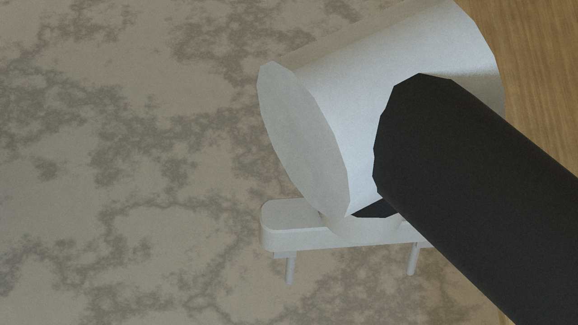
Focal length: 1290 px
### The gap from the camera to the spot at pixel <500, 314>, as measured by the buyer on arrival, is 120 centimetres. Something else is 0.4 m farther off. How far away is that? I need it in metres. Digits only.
1.6

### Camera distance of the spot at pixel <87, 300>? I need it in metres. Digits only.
1.92

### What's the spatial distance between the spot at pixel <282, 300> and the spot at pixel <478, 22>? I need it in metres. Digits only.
0.661

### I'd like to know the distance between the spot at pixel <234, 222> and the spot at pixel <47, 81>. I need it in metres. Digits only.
0.44

